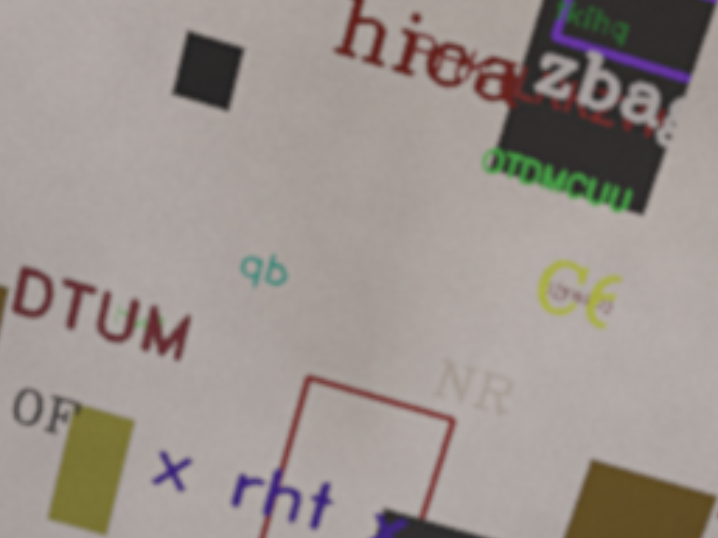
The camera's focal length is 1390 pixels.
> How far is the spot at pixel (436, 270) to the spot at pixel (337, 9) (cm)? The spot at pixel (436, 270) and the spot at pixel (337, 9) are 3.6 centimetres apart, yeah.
3.6 centimetres
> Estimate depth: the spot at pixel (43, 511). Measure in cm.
~20.3 centimetres
